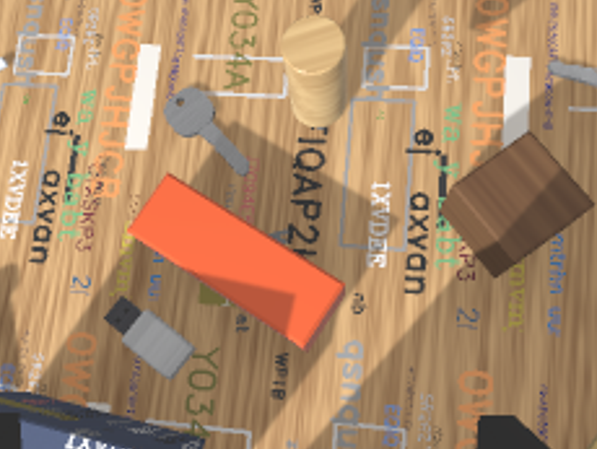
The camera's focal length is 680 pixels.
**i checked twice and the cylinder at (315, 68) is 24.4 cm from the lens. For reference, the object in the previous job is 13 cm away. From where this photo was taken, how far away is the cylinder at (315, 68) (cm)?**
24.4 cm

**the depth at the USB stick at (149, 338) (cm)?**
26.6 cm

